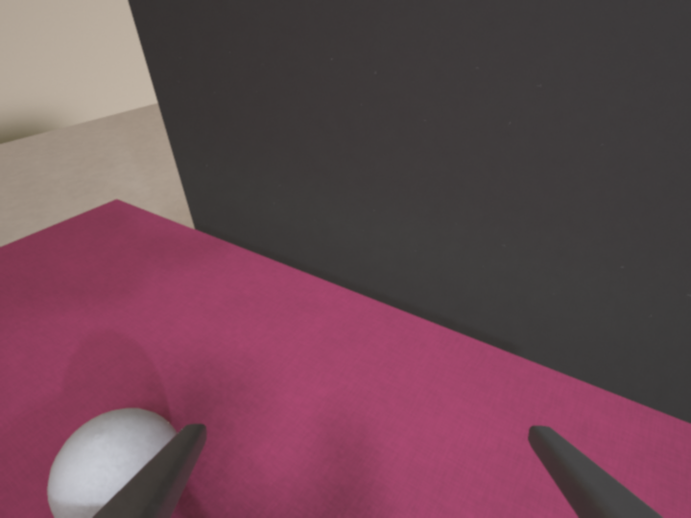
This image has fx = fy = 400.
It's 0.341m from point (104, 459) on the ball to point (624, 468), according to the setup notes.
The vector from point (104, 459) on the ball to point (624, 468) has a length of 0.341m.
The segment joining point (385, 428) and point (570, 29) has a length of 0.365m.
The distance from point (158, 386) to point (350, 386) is 0.172m.
